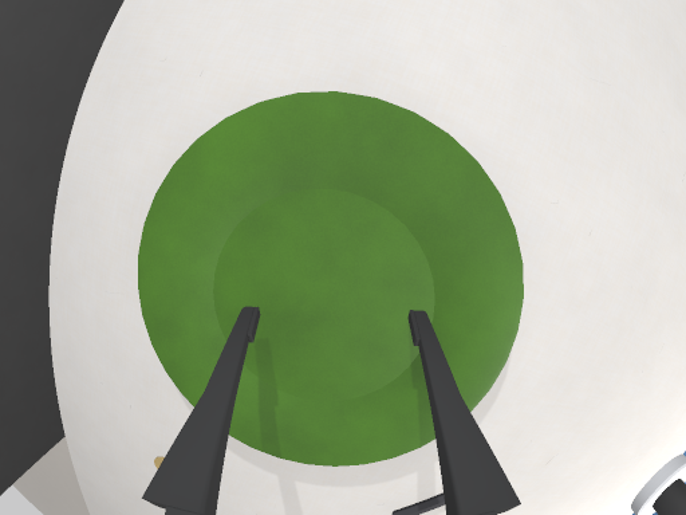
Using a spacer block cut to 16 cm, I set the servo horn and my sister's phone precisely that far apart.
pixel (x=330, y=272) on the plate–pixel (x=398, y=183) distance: 5 cm.
